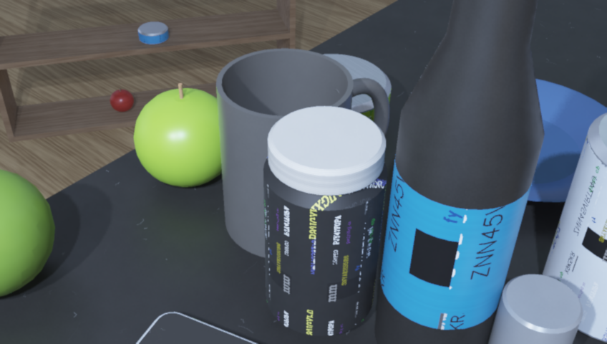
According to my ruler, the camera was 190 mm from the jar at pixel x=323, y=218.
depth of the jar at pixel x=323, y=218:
190 mm.
